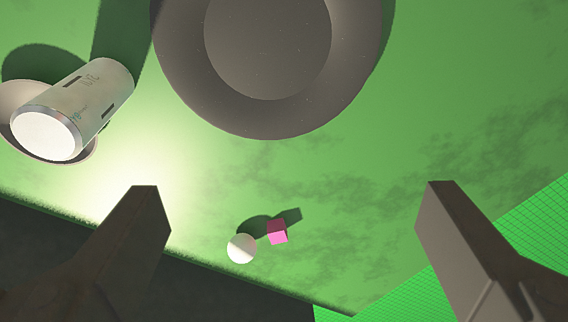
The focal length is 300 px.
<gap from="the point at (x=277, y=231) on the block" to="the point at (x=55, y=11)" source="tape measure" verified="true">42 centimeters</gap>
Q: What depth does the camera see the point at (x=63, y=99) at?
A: It's 26.8 centimeters away.
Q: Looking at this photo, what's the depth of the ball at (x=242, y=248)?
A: Depth: 51.7 centimeters.
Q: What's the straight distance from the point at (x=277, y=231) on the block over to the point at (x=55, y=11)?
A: It comes to 42 centimeters.
